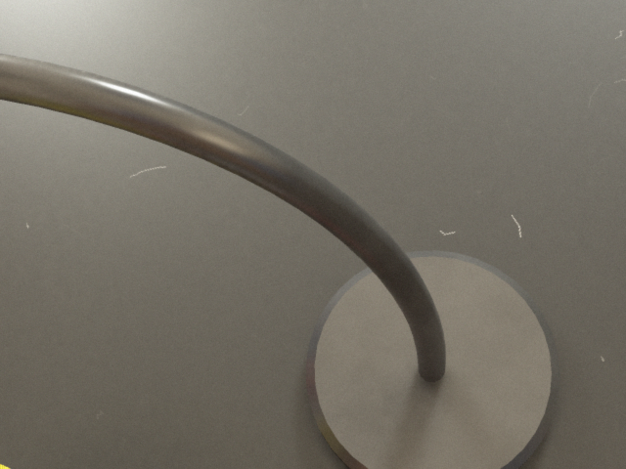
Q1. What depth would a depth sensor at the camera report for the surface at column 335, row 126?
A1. around 713 millimeters

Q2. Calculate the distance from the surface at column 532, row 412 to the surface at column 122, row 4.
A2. around 343 millimeters

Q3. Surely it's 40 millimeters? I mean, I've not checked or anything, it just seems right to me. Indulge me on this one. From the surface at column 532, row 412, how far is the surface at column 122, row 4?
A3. around 343 millimeters

